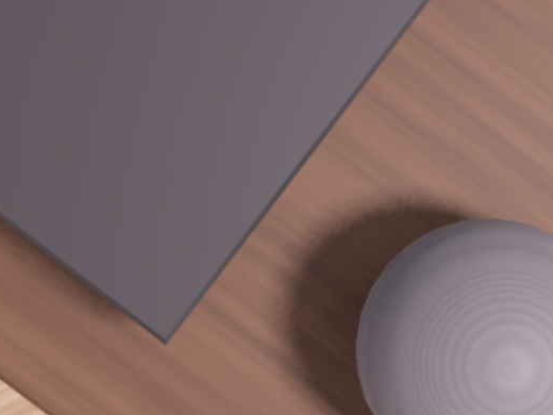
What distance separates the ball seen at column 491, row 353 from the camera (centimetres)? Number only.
24.9
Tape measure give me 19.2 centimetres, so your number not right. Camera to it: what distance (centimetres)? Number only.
19.2
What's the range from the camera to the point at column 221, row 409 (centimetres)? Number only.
22.2
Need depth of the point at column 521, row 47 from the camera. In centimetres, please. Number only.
22.2
